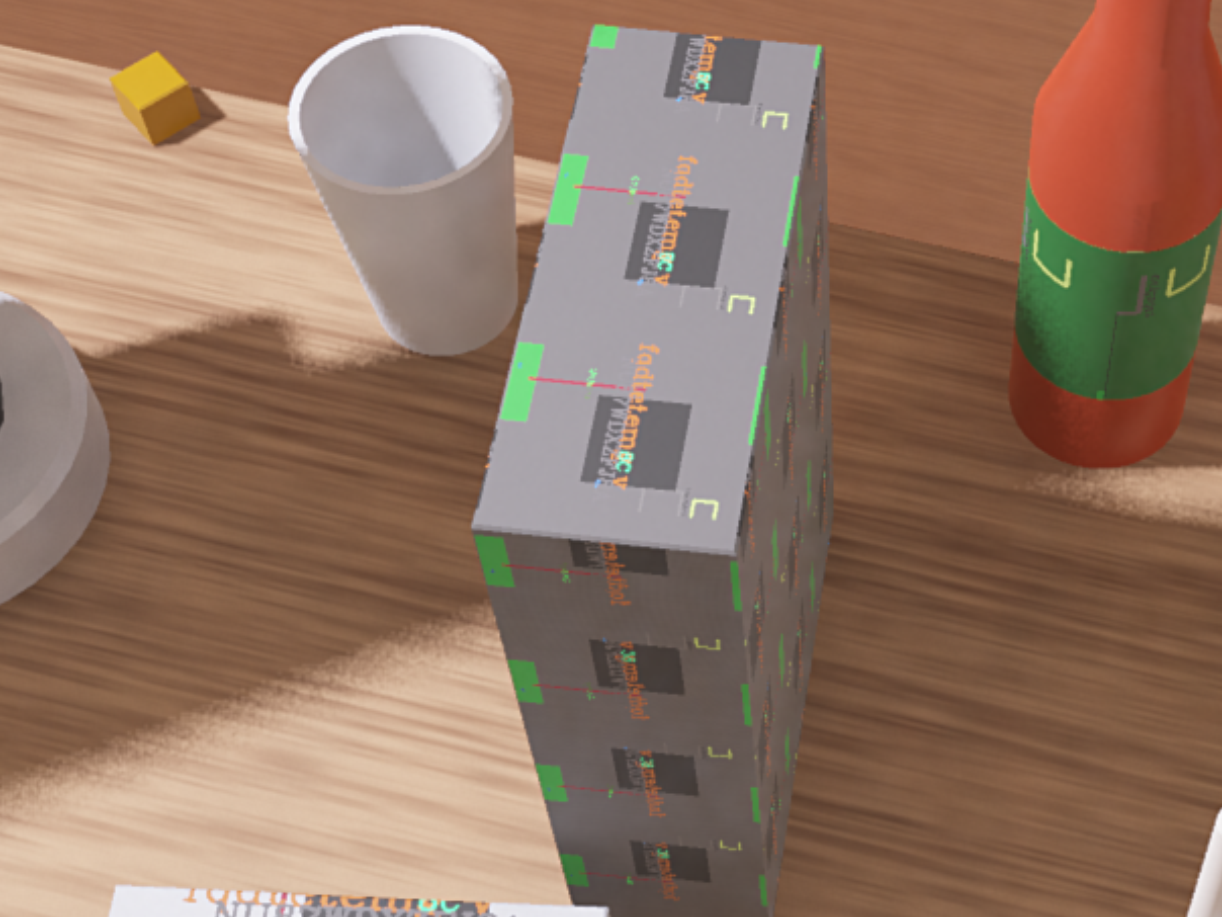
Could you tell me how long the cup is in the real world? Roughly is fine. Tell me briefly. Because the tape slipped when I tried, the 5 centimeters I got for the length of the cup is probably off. close to 11 centimeters
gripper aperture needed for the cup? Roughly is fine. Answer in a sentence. My estimate is 6 centimeters.
